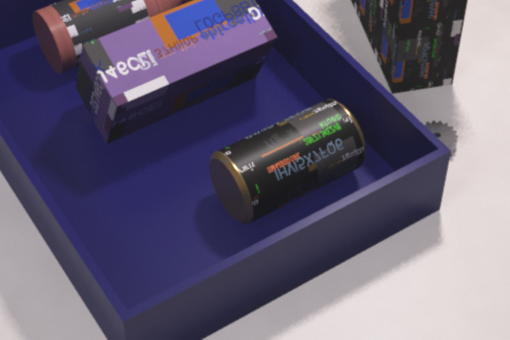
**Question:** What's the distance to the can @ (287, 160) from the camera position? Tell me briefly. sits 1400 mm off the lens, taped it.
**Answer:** It's 1400 mm.

